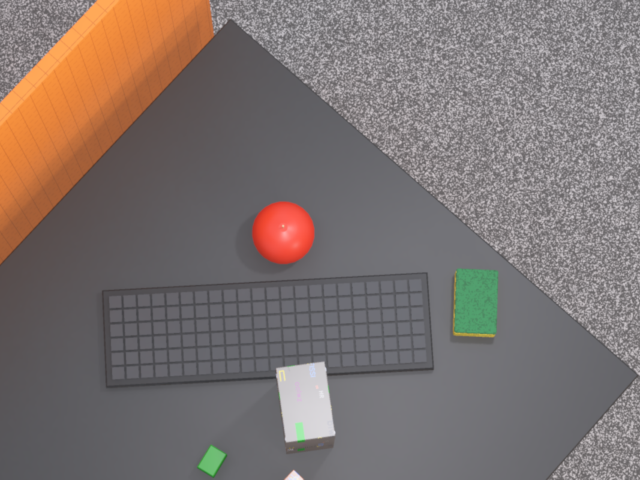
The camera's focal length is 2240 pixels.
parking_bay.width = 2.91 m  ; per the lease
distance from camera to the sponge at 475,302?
2.95 m
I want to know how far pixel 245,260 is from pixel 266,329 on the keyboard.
0.1 m
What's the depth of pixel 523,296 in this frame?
2.99 m
